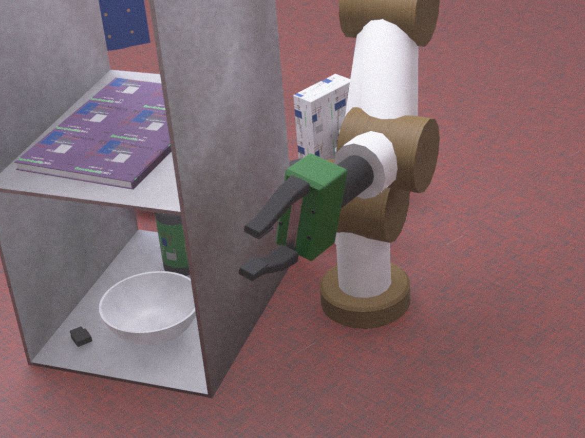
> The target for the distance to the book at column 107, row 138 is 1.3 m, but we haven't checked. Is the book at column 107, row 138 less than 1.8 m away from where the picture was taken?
Yes
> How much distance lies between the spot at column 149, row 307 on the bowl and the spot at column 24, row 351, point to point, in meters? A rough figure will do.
It comes to 0.2 m.
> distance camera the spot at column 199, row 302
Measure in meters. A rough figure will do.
Depth: 1.3 m.
